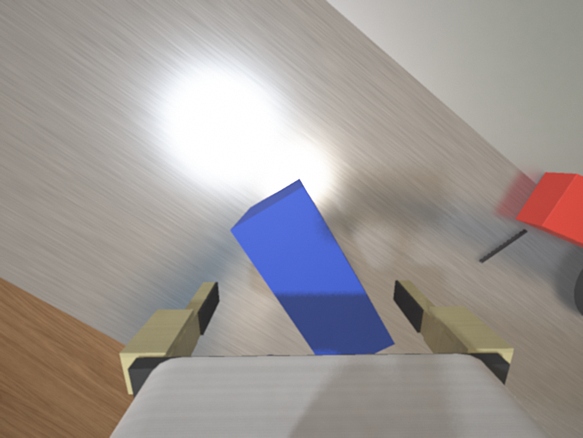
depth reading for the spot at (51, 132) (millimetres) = 182
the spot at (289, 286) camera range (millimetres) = 141
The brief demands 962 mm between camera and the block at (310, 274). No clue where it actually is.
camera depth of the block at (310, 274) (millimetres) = 139
